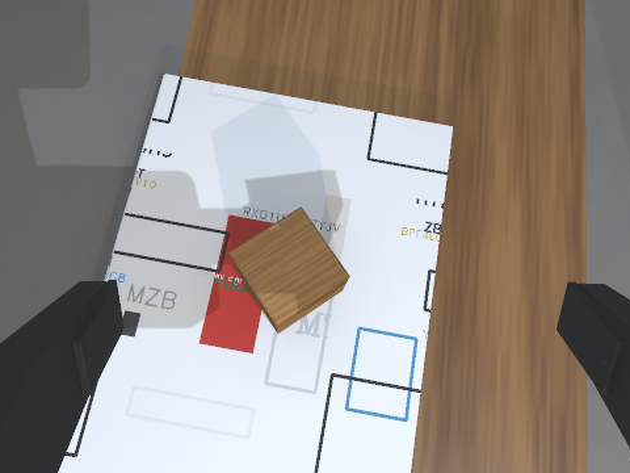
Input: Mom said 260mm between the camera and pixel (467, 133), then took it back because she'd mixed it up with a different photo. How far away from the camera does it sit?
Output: 317mm
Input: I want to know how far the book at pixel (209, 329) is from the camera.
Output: 268mm
